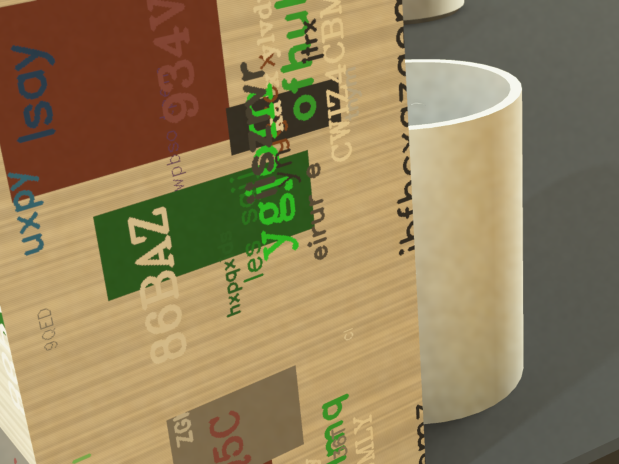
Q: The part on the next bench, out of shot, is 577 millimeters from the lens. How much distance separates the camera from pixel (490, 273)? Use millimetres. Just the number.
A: 296
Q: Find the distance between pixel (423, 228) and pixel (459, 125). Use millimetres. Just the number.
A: 29
